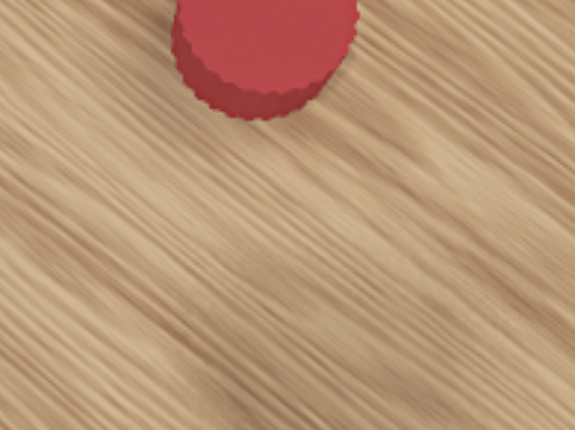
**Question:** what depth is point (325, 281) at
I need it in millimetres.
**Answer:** I'd estimate 331 millimetres.

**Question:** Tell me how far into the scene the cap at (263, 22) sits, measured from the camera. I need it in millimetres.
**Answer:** I'd estimate 311 millimetres.

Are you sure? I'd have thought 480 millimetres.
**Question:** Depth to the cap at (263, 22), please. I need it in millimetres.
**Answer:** Roughly 311 millimetres from the viewpoint.

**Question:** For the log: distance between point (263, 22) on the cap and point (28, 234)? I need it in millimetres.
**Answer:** They're about 93 millimetres apart.

